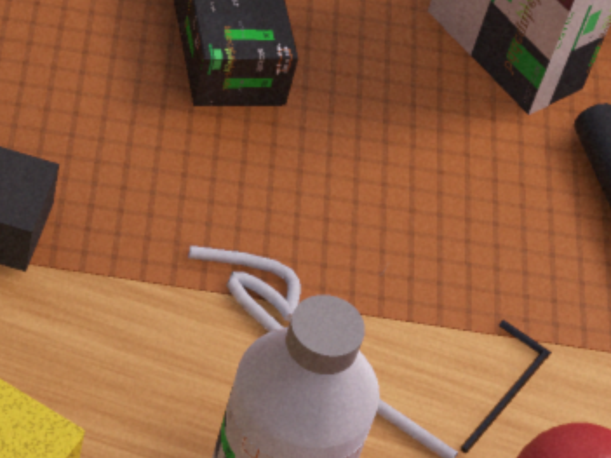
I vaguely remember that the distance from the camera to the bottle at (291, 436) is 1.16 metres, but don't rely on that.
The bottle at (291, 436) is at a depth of 0.86 metres.
